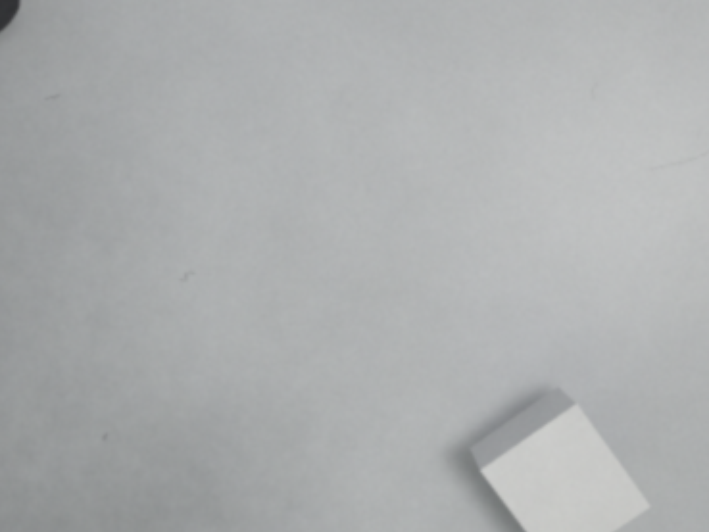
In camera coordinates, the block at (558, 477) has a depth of 19.4cm.
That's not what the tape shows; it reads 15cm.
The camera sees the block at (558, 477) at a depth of 15cm.
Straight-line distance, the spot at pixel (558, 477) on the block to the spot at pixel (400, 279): 5.1cm.
